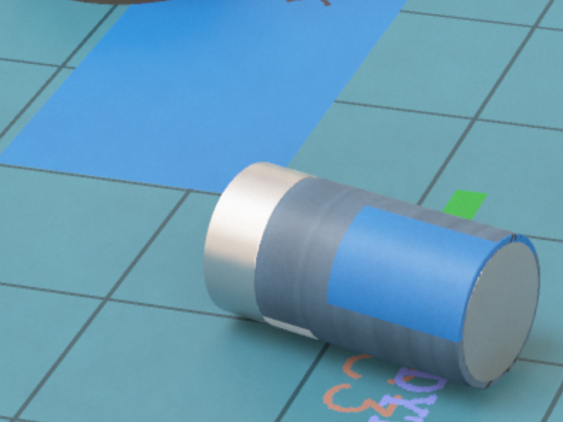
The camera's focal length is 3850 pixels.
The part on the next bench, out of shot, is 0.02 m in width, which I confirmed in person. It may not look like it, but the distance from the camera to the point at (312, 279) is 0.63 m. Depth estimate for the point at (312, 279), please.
0.63 m
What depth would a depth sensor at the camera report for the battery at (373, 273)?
0.62 m
